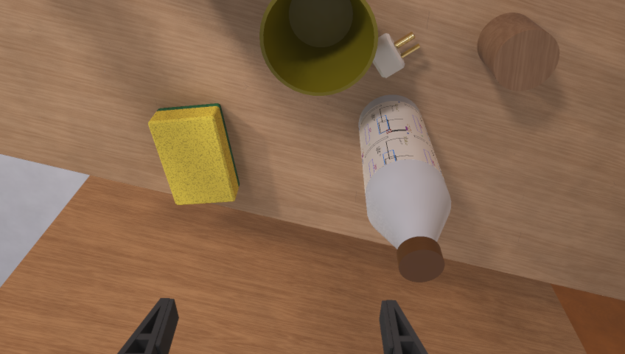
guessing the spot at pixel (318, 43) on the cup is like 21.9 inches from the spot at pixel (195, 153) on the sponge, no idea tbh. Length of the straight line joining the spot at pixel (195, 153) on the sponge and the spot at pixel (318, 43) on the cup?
Around 6.5 inches, point to point.
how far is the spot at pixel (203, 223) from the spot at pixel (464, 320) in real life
Straight line: 21.1 inches.
